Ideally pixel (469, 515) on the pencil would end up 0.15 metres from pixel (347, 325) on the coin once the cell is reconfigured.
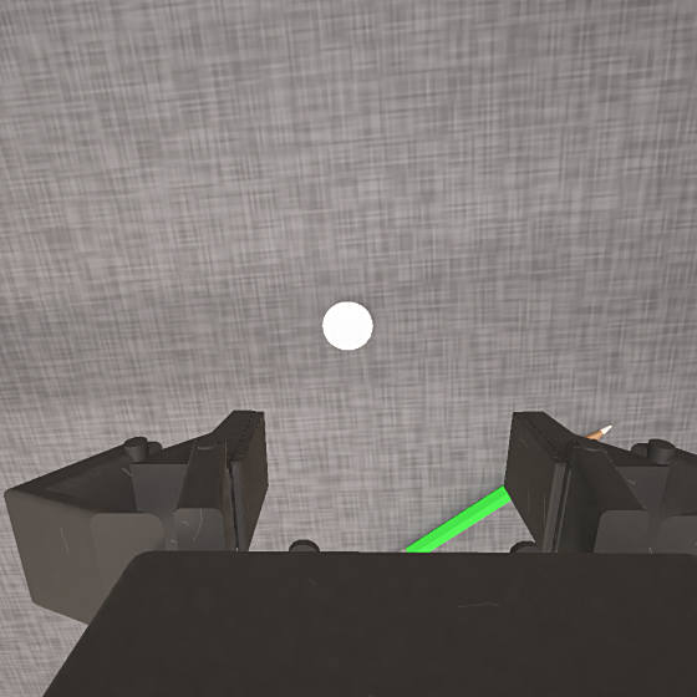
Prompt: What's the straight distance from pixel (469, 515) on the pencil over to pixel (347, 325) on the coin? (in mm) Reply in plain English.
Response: A string stretched from pixel (469, 515) on the pencil to pixel (347, 325) on the coin would measure 124mm.

